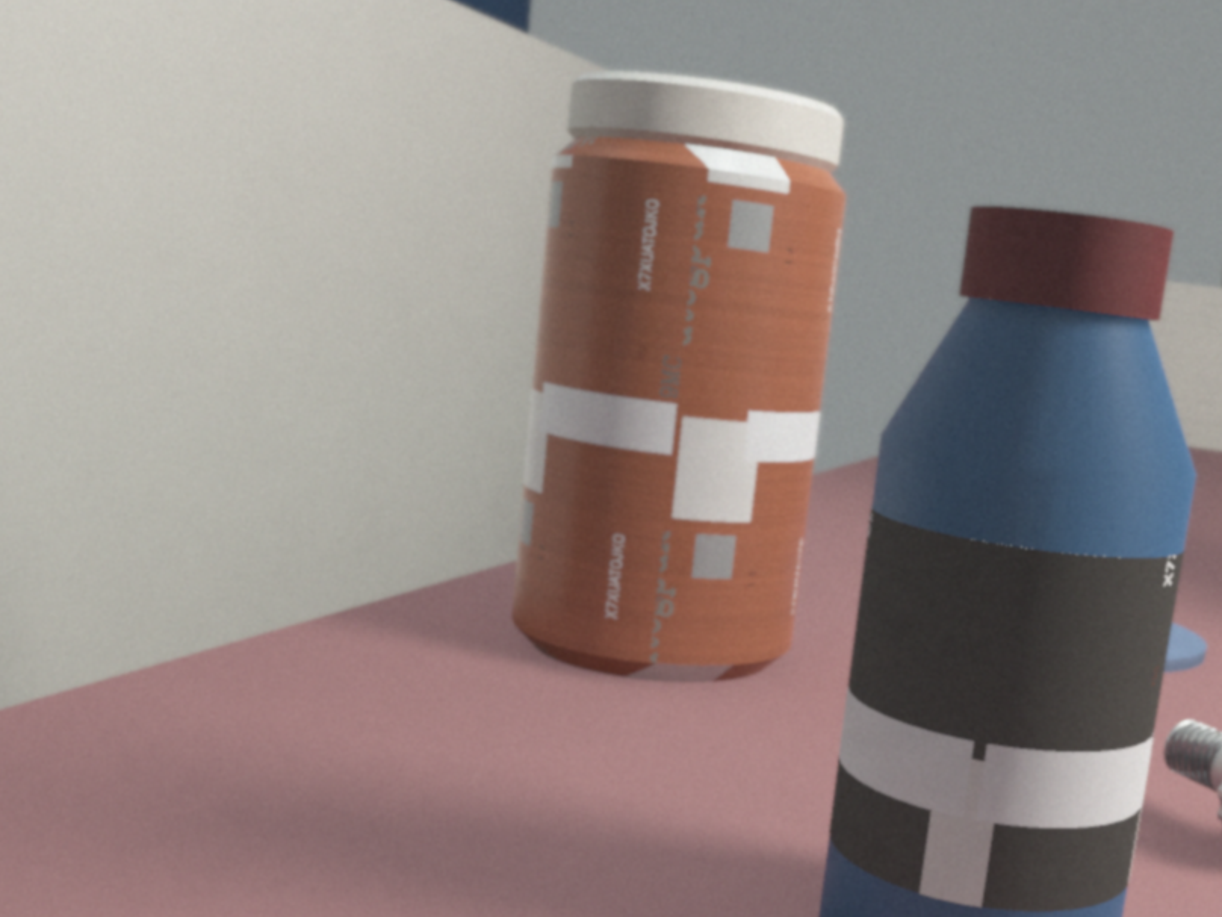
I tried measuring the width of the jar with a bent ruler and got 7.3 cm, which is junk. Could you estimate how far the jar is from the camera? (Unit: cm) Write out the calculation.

True span ≈ 7.1 cm
Opposite edges: (534, 365), (822, 393)
Span in the image = √((822 - 534)² + (393 - 365)²) = 289 px
Focal length ≈ 1530 px
Depth = focal length · true span / span in the image = 1530 · 7.1 / 289 = 37.6 cm
